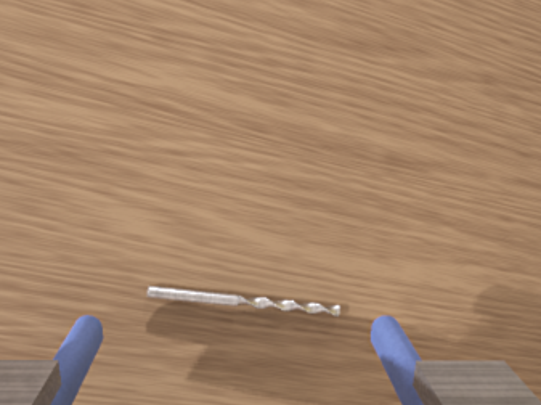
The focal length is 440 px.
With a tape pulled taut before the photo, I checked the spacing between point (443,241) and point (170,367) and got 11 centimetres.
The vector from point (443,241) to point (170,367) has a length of 11 centimetres.
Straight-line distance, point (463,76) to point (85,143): 15 centimetres.
